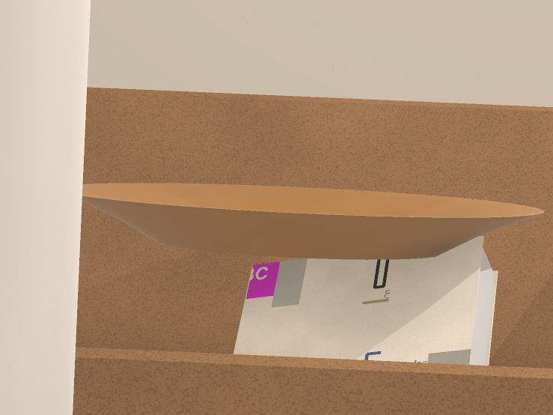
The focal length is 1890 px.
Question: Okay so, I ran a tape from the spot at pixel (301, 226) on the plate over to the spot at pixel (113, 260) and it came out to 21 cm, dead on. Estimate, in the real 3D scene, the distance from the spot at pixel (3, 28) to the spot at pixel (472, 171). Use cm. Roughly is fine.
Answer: About 46 cm

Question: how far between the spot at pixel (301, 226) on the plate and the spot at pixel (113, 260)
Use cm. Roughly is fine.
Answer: 21 cm

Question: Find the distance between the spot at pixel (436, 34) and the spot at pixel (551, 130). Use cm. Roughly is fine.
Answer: About 264 cm

